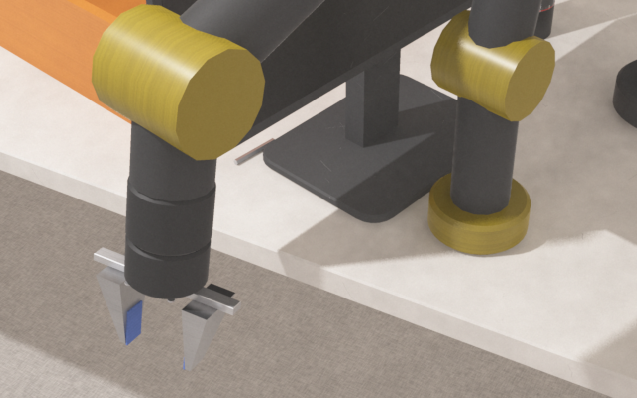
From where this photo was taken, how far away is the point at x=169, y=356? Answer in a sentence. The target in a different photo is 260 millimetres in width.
It's roughly 1863 millimetres from the lens.
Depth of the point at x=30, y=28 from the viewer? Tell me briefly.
About 1311 millimetres.
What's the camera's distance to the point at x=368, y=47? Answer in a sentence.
It's 1111 millimetres away.
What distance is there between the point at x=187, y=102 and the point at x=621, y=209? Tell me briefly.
Roughly 592 millimetres in a straight line.
